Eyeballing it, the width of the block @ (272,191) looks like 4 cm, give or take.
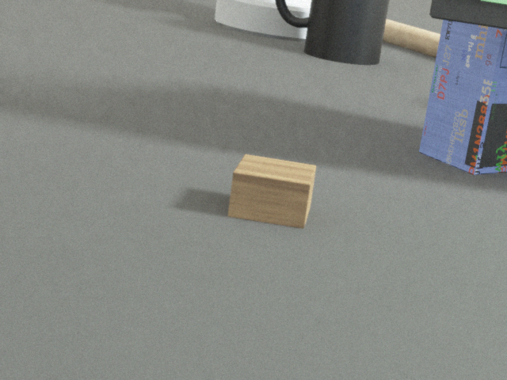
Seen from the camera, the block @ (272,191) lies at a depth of 36 cm.
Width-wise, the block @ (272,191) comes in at 3 cm.
